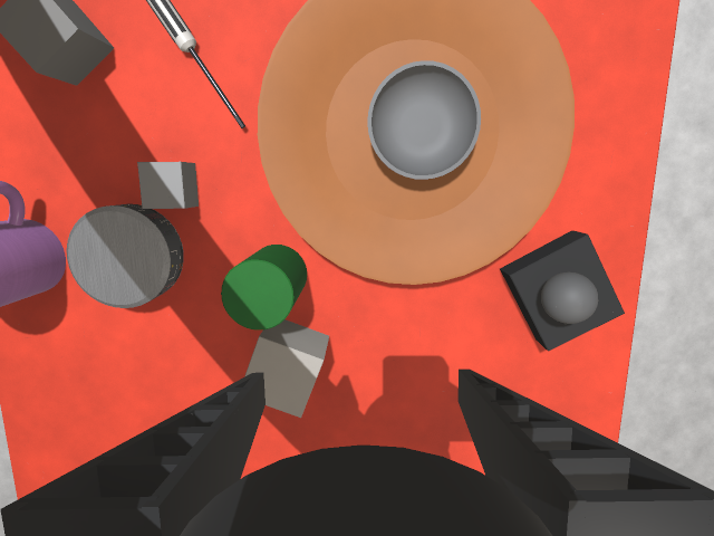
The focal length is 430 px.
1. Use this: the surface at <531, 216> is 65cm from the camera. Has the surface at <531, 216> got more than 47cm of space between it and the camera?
Yes.
